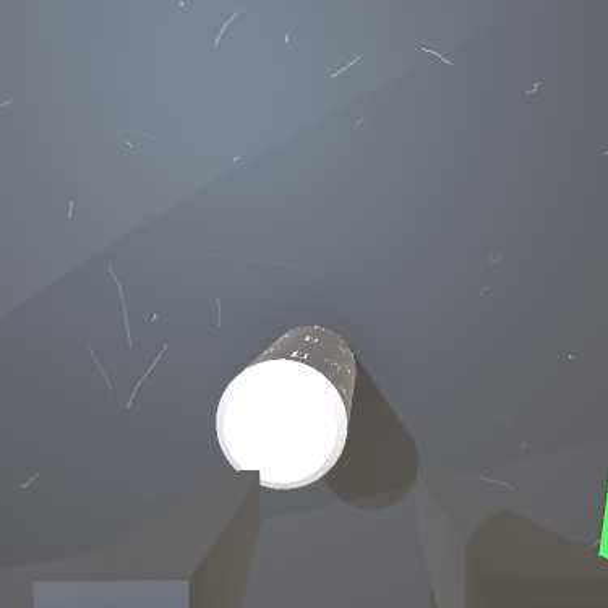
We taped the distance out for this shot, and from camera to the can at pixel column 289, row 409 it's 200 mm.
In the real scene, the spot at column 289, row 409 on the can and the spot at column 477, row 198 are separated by 146 mm, point to point.
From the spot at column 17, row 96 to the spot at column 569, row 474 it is 308 mm.
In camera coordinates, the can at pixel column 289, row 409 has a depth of 200 mm.
